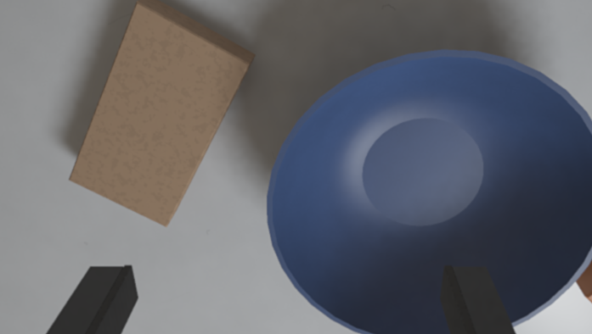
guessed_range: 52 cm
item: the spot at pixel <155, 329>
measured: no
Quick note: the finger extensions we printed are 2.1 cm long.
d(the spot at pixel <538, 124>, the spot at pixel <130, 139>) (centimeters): 21.7
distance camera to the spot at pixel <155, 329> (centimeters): 38.4
